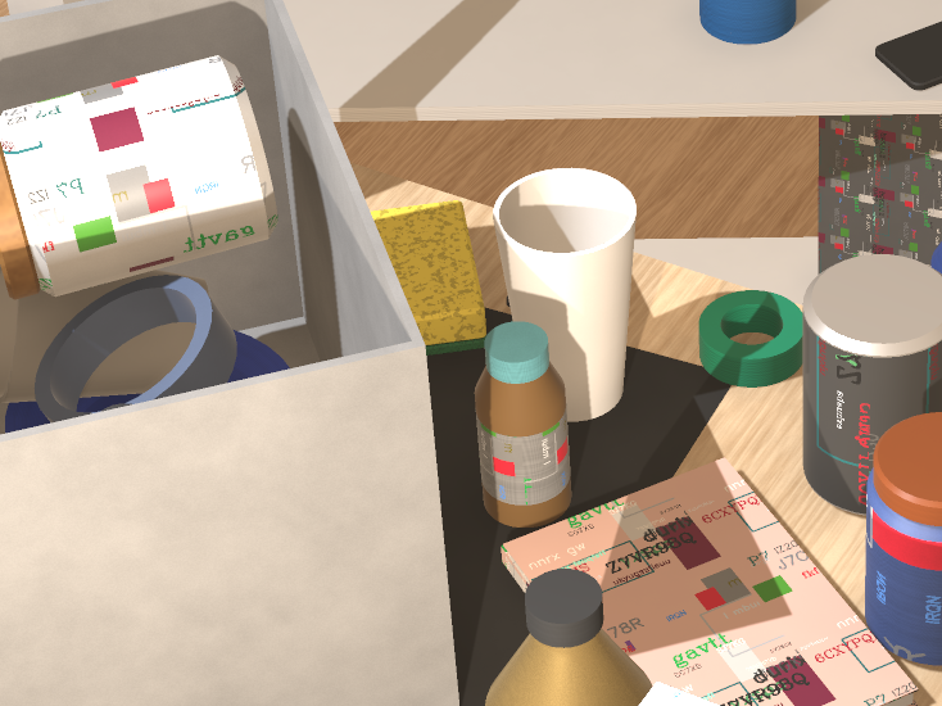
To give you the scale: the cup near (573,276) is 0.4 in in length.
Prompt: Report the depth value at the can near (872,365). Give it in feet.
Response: 4.9 feet.

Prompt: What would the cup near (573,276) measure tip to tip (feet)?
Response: About 0.4 feet, going by the photo. Is 0.4 in a typo?

